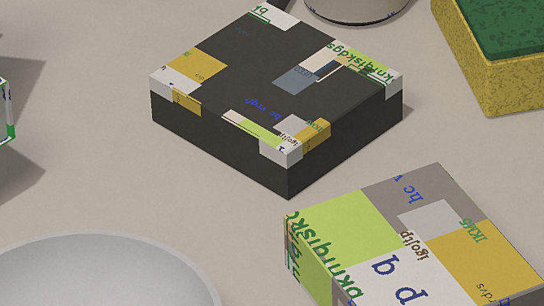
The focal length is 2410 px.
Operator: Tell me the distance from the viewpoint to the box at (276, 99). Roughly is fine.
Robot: 1.06 m.
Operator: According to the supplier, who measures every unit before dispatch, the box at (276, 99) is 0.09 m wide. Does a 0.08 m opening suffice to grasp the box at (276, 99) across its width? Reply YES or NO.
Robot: NO.
